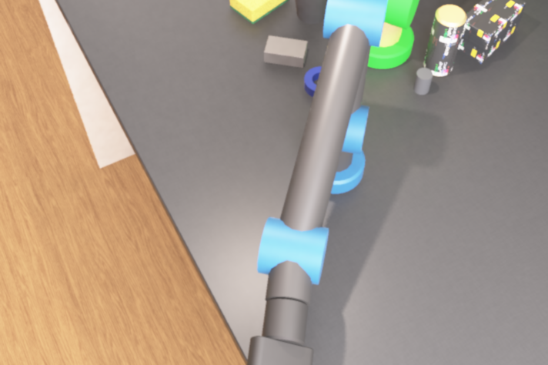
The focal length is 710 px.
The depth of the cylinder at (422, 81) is 1.25 meters.
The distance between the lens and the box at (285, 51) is 1.29 meters.
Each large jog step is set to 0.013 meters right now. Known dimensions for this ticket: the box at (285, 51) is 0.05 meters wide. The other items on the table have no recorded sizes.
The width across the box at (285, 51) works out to 0.05 meters.
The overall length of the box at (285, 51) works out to 0.08 meters.
